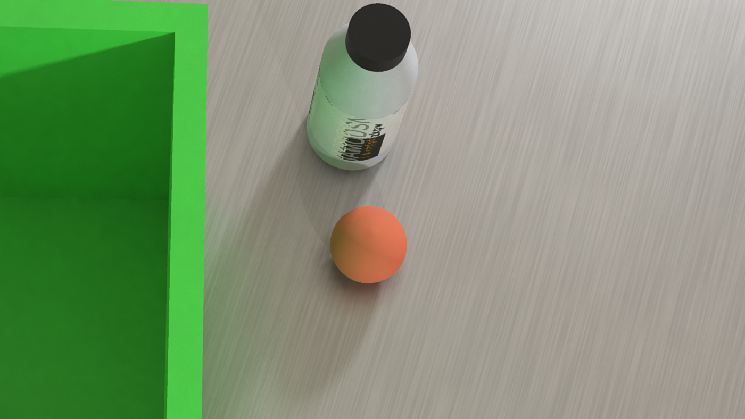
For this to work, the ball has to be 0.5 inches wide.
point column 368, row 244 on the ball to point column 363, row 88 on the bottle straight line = 3.4 inches.
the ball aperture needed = 1.5 inches.
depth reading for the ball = 36.8 inches.
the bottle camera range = 35.2 inches.
